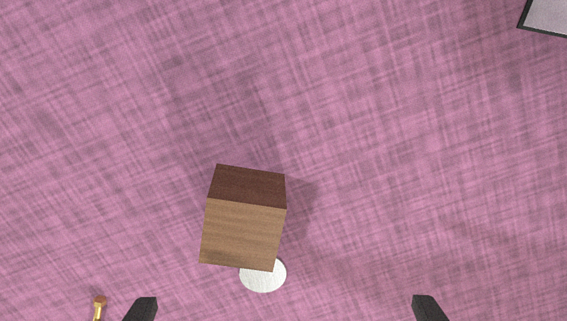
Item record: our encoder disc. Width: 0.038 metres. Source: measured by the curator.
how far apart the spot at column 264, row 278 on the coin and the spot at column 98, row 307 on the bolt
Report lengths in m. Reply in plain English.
It's about 0.092 metres.
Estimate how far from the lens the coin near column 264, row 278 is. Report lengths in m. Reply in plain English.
About 0.222 metres from the camera.
